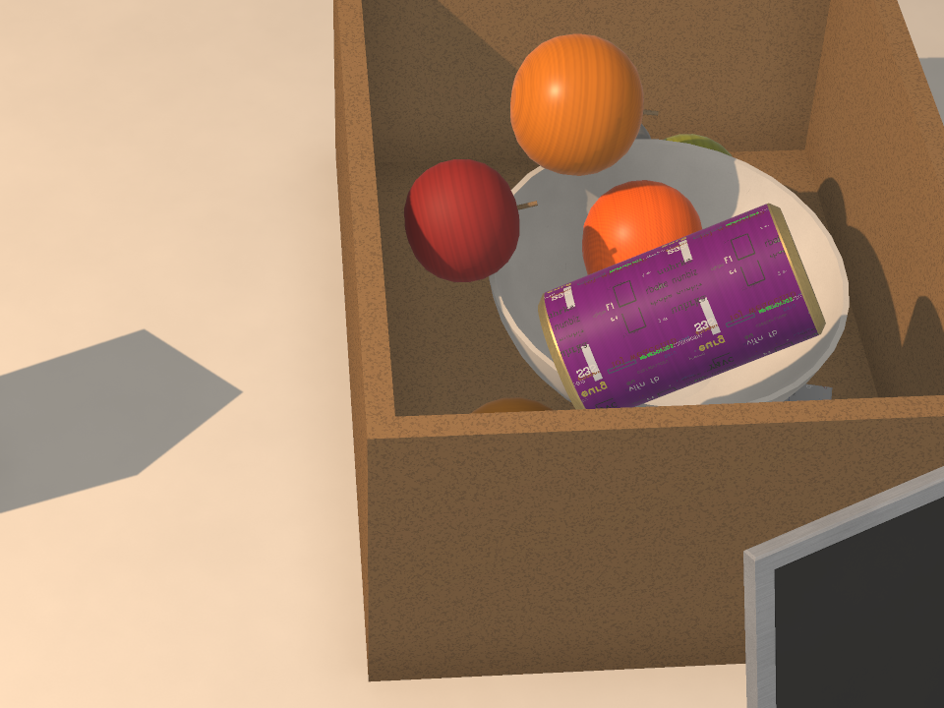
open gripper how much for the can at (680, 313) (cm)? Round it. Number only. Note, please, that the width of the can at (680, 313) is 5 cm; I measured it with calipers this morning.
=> 5
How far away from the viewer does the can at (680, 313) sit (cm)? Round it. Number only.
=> 79
